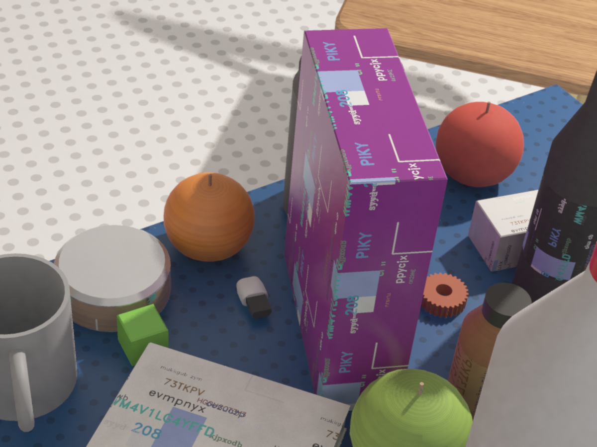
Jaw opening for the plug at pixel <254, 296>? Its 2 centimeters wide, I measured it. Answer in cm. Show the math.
Physical span ≈ 2.0 cm (from the question)
So the width is 2.0 cm.
